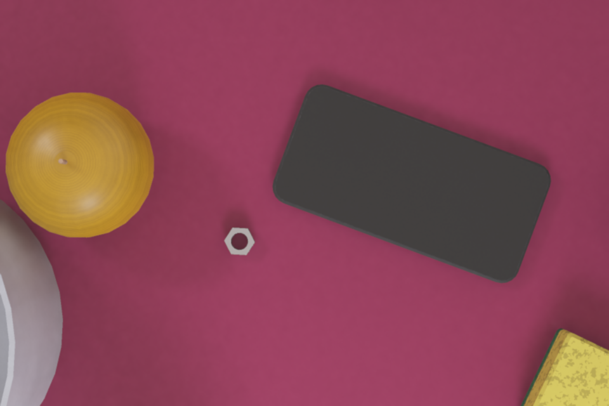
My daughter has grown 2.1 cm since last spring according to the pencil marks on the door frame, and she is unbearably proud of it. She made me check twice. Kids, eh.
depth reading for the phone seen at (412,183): 63.5 cm
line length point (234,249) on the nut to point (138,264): 6.1 cm
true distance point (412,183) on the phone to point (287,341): 12.4 cm
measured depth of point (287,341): 64.3 cm
